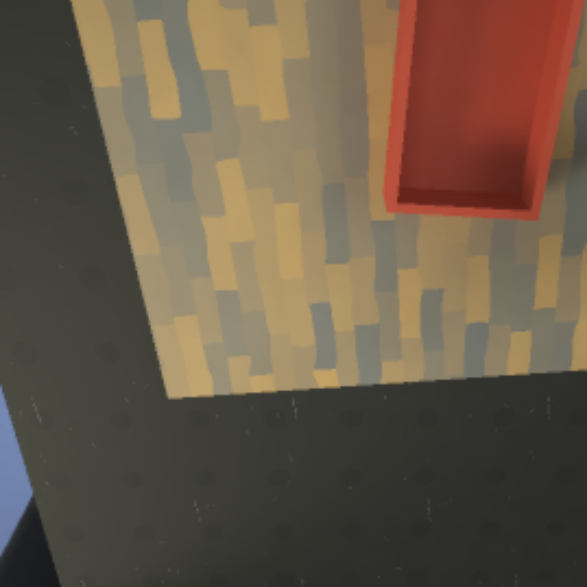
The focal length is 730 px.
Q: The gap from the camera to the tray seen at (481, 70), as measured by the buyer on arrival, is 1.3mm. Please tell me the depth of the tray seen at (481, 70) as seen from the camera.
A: About 366mm, going by the photo. Is 1.3mm a typo?
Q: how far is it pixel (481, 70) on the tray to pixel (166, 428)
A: 281mm
